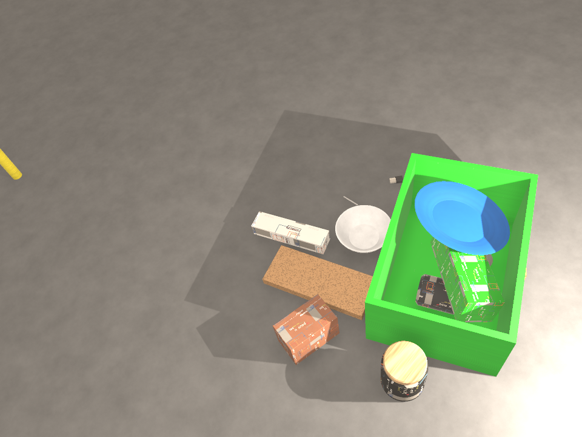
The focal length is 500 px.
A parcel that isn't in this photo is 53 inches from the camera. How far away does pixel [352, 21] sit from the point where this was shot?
67.5 inches
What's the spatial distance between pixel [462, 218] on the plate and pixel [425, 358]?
12.2 inches
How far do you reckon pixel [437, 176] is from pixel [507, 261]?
9.4 inches
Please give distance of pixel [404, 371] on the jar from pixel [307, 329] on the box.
8 inches
